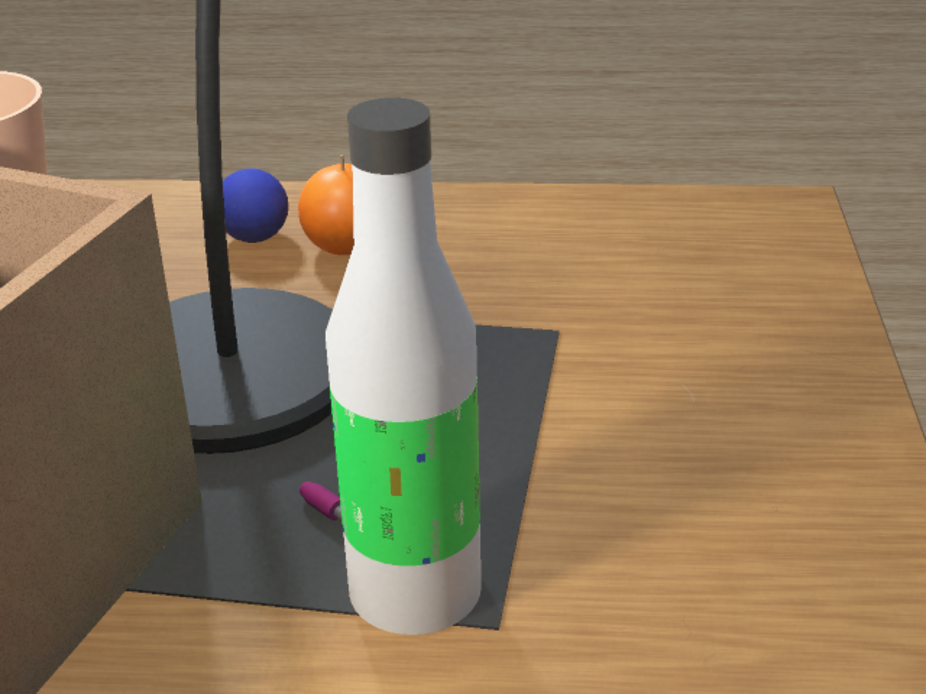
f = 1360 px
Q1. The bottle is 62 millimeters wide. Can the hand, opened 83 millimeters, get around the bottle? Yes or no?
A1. Yes.

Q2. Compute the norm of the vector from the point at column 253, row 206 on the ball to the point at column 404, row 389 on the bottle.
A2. Approximately 406 millimeters.

